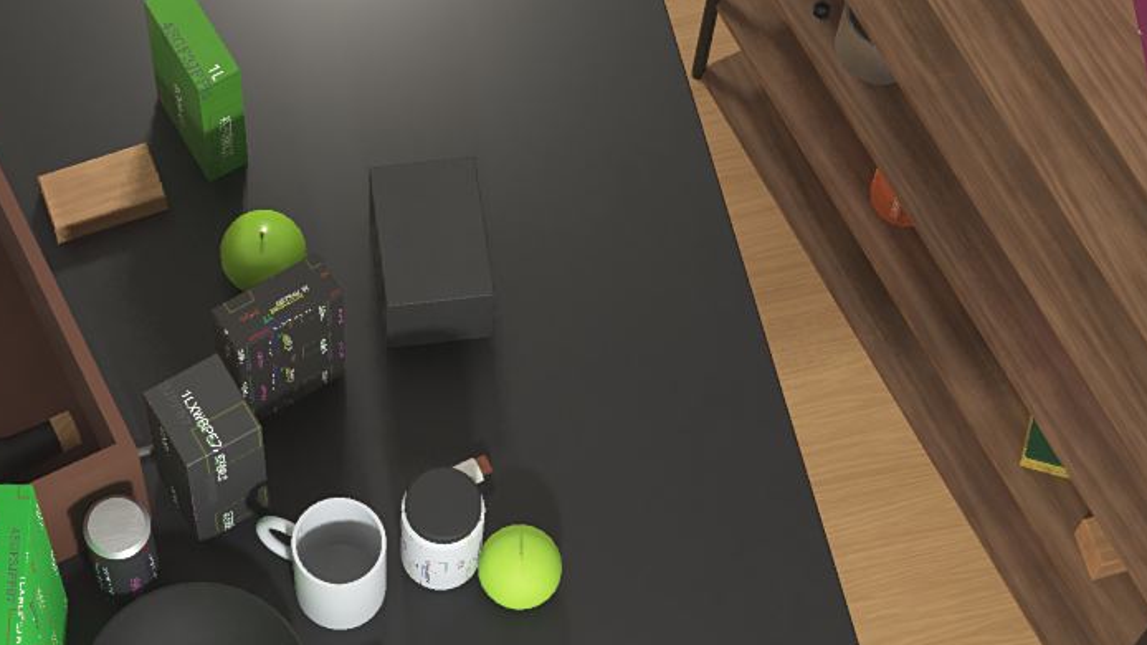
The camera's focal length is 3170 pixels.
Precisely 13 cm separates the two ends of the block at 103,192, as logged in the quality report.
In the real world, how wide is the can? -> about 7 cm
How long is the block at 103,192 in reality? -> 13 cm
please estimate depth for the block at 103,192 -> about 358 cm
